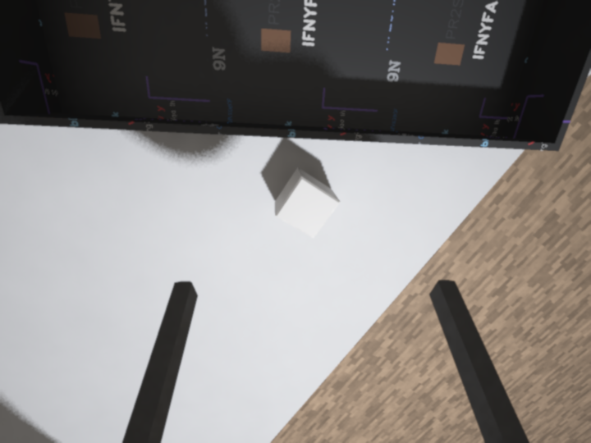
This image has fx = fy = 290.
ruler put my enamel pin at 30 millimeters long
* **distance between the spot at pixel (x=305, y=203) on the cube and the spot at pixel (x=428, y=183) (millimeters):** 92
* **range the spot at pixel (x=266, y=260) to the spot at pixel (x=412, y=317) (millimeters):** 1170
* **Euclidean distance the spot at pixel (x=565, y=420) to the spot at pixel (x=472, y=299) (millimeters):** 1092
